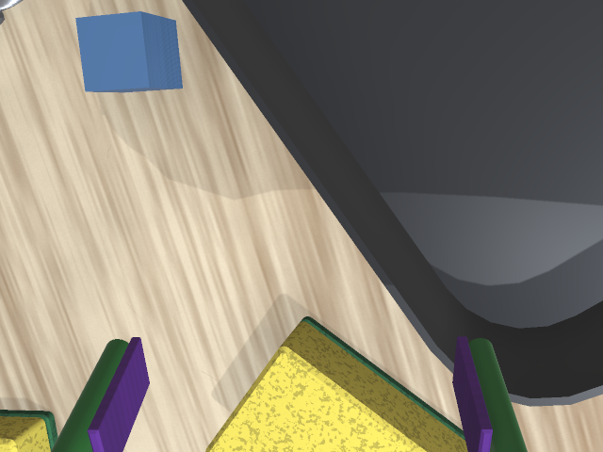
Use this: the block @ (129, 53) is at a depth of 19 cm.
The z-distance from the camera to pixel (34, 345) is 25 cm.
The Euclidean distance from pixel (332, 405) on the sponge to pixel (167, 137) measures 10.6 cm.
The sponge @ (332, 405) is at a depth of 18.6 cm.
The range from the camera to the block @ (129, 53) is 19 cm.
